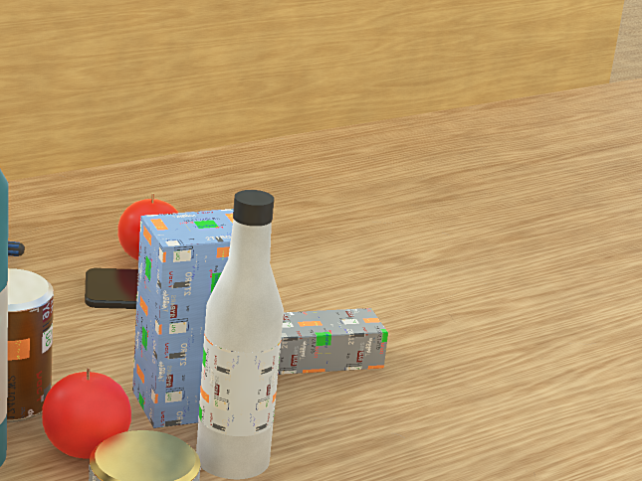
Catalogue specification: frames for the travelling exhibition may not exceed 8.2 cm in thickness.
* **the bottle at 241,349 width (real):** 5.8 cm.
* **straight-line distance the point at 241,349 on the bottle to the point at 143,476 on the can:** 12.1 cm.
